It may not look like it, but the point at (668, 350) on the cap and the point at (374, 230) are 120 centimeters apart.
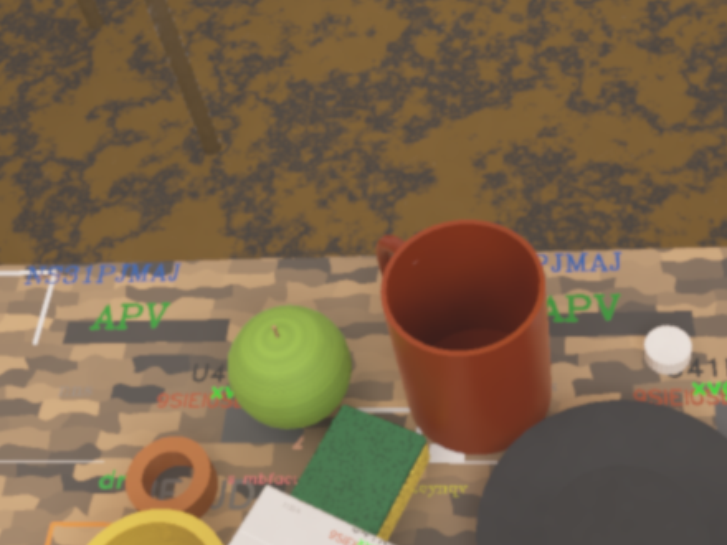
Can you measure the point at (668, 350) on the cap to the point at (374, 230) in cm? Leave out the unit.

120

